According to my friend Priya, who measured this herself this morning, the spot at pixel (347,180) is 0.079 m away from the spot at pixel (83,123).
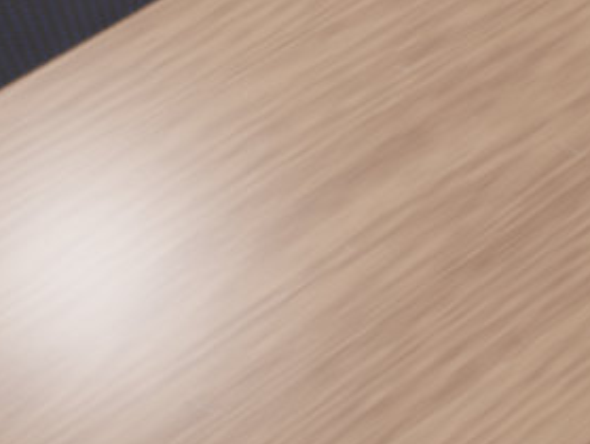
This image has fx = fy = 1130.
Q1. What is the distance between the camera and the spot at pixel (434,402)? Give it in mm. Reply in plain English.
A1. That's 313 mm.

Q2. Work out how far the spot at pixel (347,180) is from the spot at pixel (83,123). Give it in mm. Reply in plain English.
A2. 79 mm

